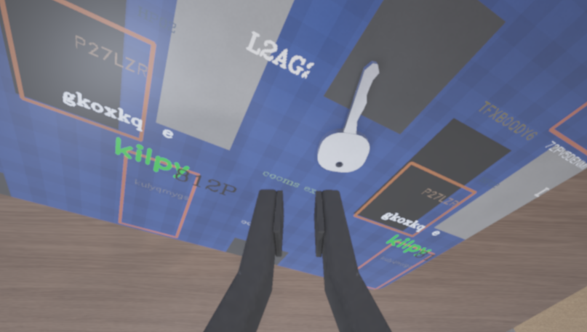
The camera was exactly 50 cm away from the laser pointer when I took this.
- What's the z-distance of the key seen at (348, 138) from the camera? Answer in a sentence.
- Measured from the camera, the key seen at (348, 138) is 12 cm away.
